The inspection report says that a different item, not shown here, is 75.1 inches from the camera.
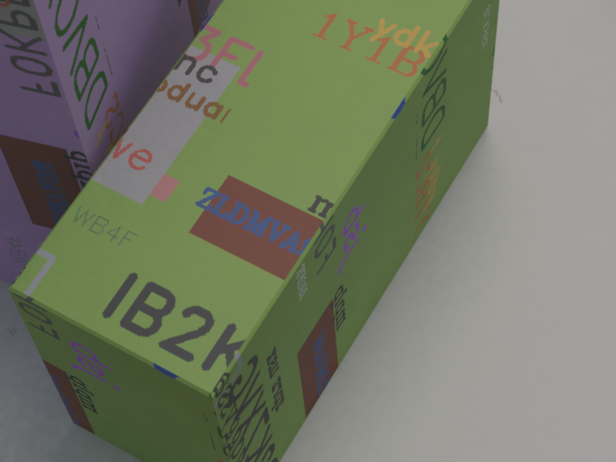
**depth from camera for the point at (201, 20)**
Close to 19 inches.

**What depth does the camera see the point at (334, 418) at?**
It's about 18.4 inches away.

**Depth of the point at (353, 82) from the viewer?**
Maybe 16.4 inches.

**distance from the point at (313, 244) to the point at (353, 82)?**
They're about 2 inches apart.

